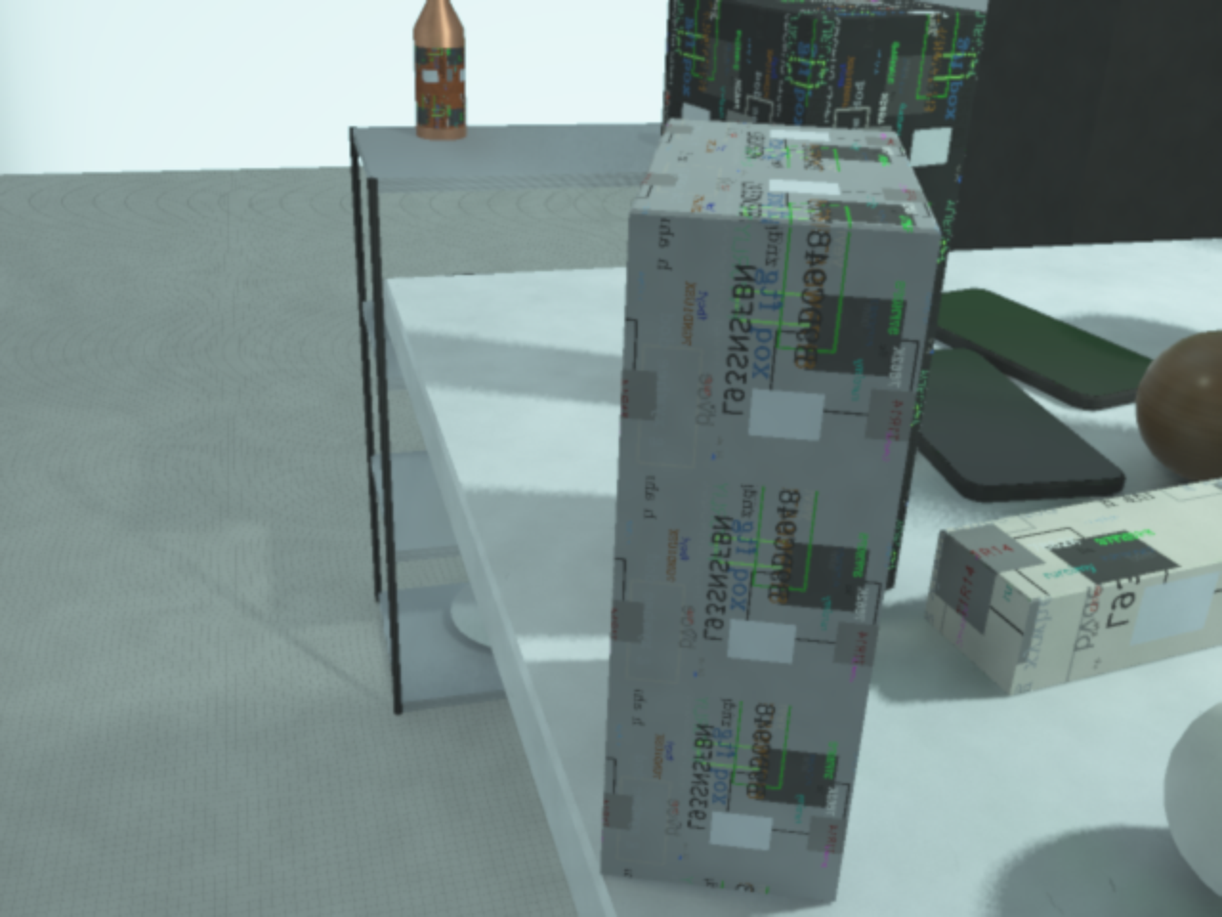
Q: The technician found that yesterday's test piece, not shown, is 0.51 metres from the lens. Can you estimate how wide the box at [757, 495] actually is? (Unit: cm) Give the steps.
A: Distance ≈ 26.4 cm
Edge pixels: (617, 488), (894, 520)
Span in pixels = √((894 - 617)² + (520 - 488)²) = 279 px
Focal length ≈ 1220 px
True span = distance × span in pixels / focal length = 26.4 × 279 / 1220 = 6.0 cm
